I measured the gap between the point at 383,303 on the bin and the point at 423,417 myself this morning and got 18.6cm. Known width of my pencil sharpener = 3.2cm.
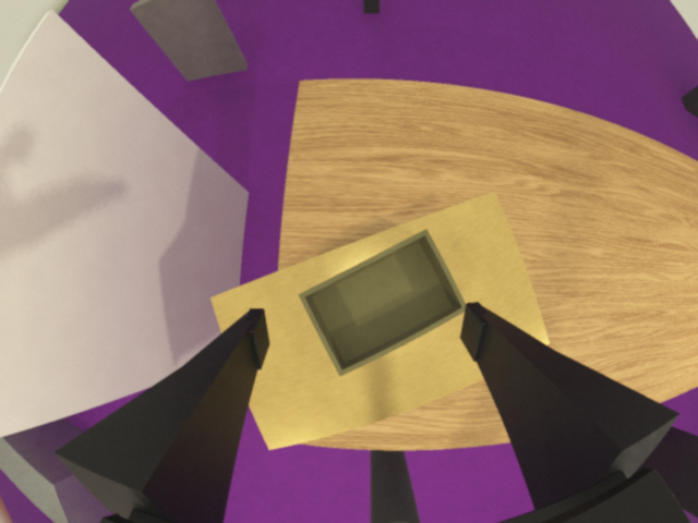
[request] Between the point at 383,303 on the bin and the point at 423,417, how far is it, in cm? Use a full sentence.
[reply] The vector from the point at 383,303 on the bin to the point at 423,417 has a length of 18.6 cm.
